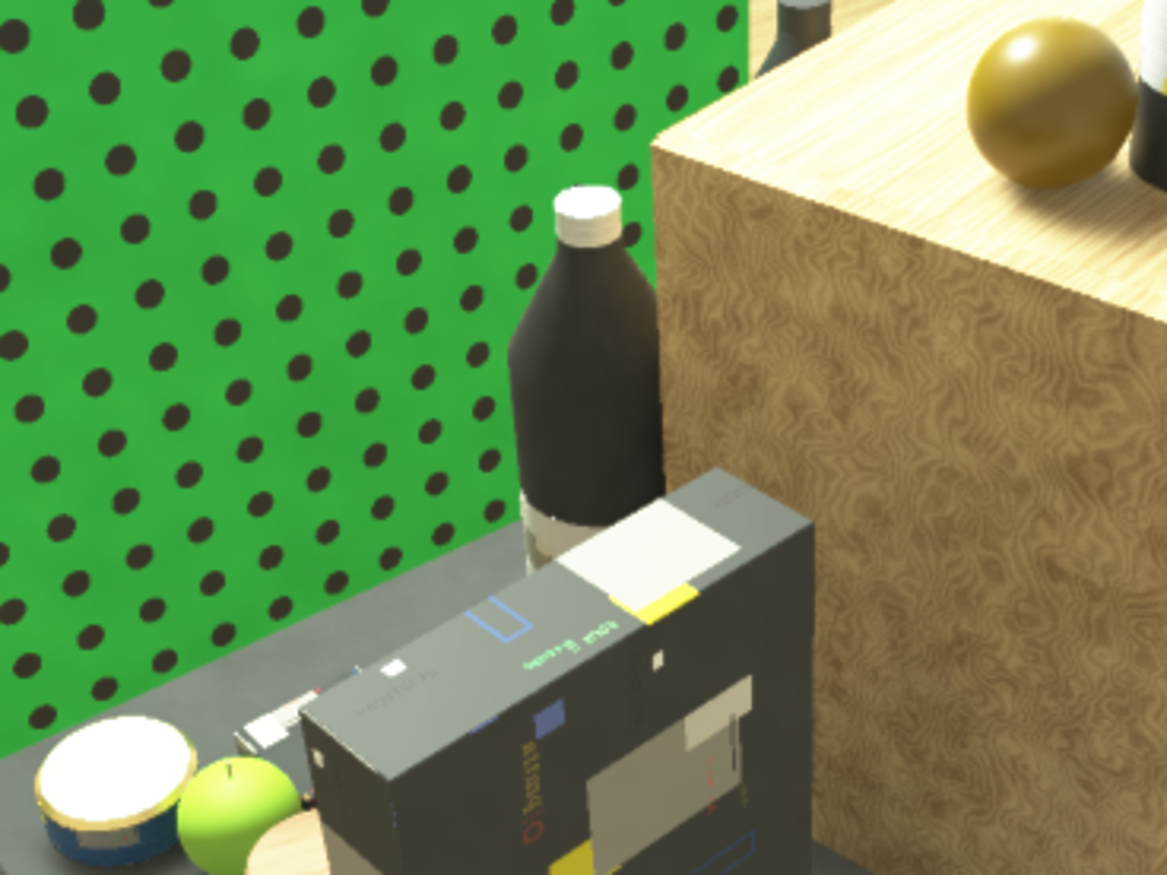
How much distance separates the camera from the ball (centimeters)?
78.1
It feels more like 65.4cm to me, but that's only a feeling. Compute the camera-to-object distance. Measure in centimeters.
78.1
